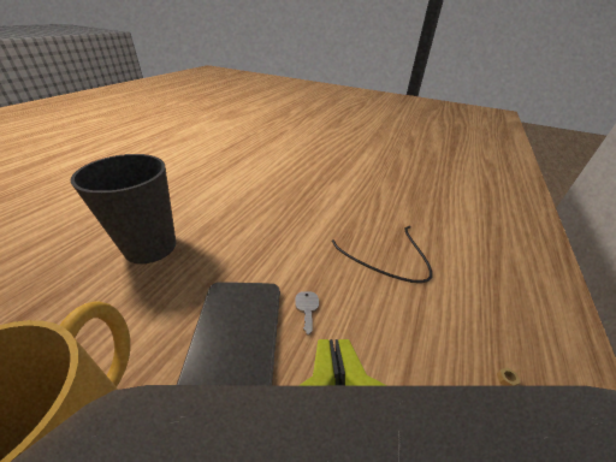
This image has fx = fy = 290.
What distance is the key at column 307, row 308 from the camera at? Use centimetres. around 27.7 cm
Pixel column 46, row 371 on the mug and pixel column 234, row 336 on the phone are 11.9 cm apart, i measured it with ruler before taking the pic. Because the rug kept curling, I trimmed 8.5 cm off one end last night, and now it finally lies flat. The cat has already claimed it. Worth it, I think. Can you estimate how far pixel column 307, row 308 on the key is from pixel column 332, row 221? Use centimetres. around 15 cm
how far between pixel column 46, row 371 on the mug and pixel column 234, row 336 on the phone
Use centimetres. 11.9 cm
